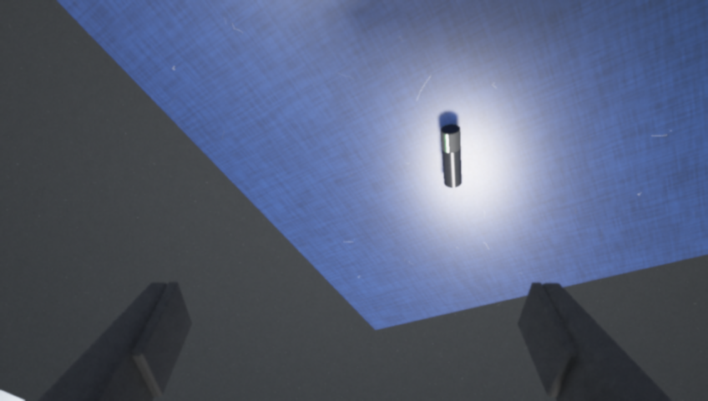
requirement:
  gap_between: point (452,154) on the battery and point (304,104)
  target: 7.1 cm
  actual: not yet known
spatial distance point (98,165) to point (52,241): 68.4 cm
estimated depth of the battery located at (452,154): 29.5 cm
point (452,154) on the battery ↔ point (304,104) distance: 11.6 cm
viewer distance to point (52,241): 196.8 cm
